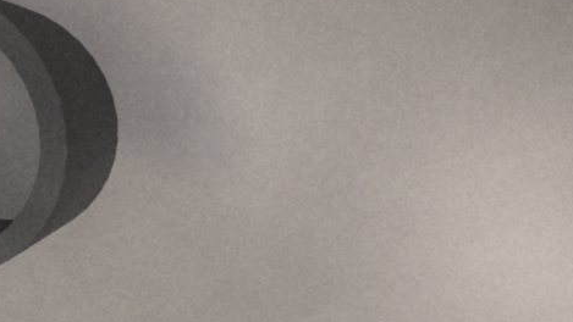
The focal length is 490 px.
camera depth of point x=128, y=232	19.6 cm
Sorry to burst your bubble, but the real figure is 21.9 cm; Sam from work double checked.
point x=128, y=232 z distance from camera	21.9 cm
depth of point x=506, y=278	22.6 cm
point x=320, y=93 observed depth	21.3 cm
